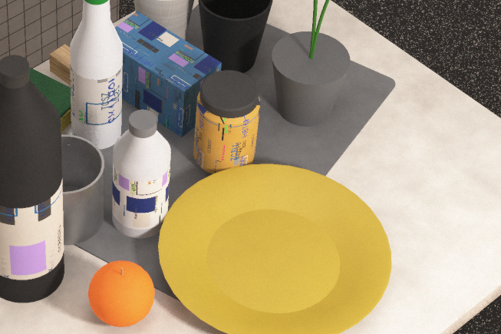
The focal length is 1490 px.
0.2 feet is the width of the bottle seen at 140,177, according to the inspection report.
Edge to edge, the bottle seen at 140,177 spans 0.2 feet.
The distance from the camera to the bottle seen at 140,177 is 5.3 feet.
